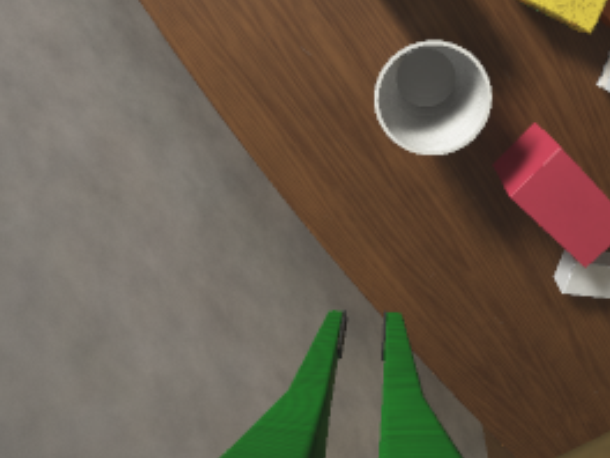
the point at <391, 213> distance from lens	0.477 m
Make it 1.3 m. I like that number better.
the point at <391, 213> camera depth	0.477 m
